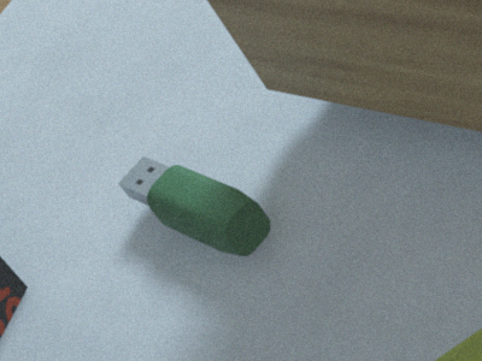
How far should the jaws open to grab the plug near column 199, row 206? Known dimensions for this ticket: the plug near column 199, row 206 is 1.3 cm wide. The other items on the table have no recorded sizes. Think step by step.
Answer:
Actual size = 1.3 cm (your figure)
Answer: 1.3 cm
